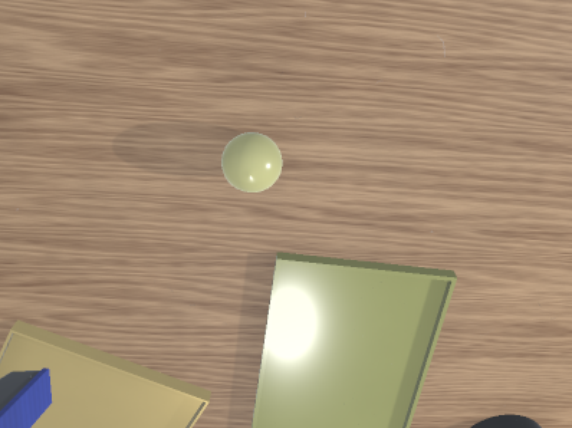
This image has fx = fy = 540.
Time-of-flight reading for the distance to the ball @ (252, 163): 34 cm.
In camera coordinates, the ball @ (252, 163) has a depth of 34 cm.
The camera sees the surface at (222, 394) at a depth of 48 cm.
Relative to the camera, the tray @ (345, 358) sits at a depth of 46 cm.
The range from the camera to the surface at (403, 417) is 49 cm.
